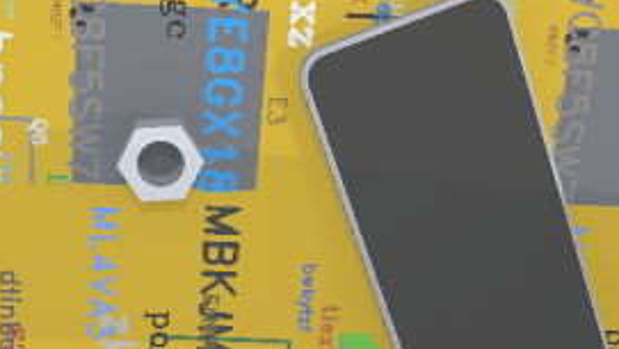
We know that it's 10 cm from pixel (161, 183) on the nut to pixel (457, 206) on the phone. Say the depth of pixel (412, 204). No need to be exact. 31 cm
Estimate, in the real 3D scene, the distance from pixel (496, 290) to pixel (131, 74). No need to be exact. 15 cm
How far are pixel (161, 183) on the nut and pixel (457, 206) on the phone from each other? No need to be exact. 10 cm
